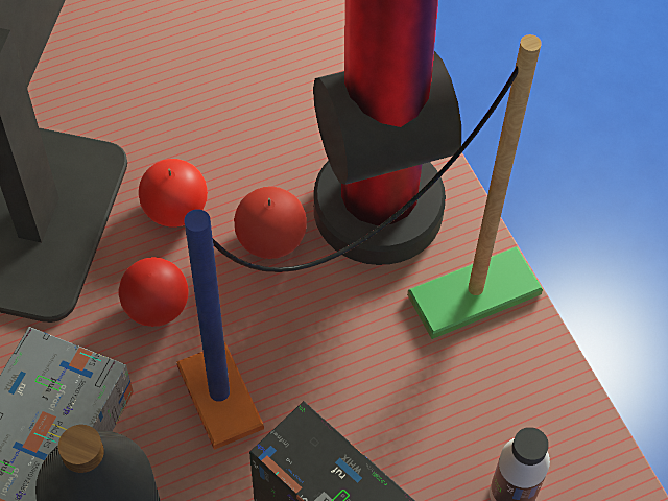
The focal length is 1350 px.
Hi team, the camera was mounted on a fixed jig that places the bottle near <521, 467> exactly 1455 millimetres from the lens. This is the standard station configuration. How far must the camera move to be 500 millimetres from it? 955 millimetres
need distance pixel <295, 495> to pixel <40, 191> around 594 millimetres
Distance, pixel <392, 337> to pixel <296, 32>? around 499 millimetres
